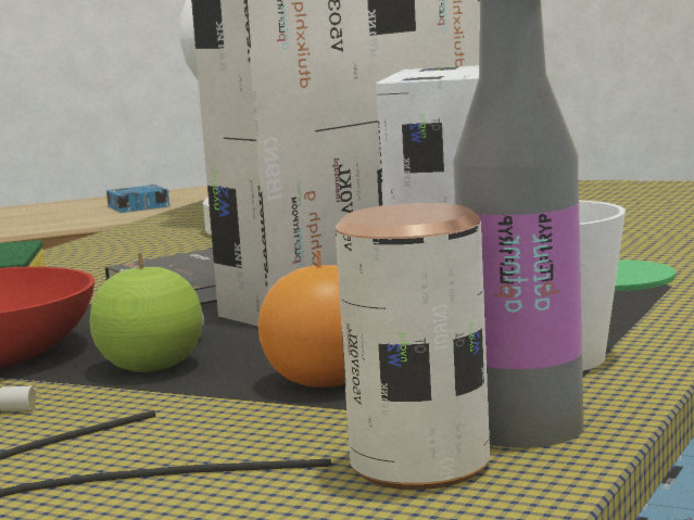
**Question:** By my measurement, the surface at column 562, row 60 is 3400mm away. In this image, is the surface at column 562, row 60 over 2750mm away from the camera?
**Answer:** yes

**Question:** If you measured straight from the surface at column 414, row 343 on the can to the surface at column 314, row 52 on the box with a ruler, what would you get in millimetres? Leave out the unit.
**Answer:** 302

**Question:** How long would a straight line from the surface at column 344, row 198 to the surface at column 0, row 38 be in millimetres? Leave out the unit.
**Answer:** 2402

